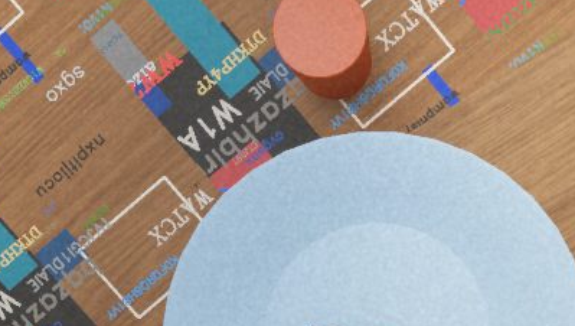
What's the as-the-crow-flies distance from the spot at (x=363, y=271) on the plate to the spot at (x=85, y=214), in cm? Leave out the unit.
14.5

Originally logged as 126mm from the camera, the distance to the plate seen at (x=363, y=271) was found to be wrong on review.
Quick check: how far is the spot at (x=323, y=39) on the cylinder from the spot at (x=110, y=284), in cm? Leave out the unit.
16.8

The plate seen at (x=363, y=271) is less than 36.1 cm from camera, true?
yes

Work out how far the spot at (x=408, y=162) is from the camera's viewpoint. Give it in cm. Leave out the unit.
22.7

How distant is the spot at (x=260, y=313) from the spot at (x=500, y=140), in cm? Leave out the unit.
14.8

